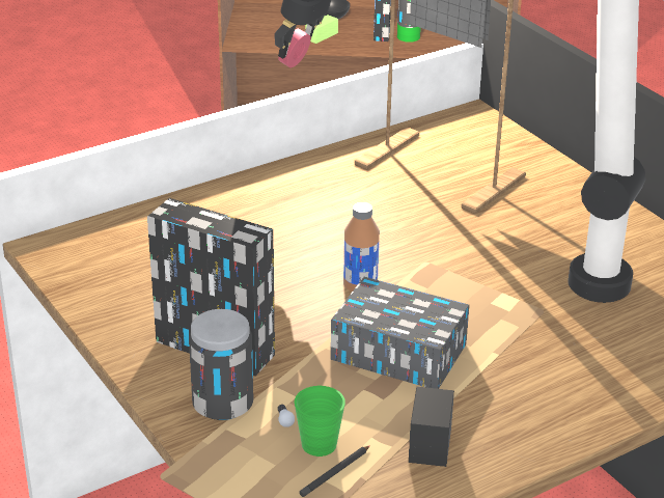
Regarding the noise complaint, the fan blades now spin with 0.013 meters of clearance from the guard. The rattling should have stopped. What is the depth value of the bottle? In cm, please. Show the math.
True size ≈ 5.1 cm
Opposite edges: (345, 246), (378, 247)
Apparent size = √((378 − 345)² + (247 − 246)²) = 33 px
Focal length ≈ 1410 px
Depth = focal length × true size / apparent size = 1410 × 5.1 / 33 = 217.9 cm
